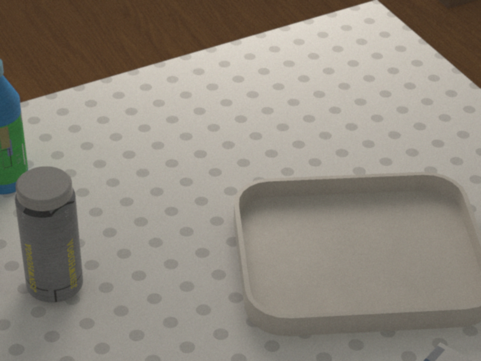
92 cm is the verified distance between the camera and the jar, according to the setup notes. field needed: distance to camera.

92 cm.

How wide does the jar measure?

~4 cm.

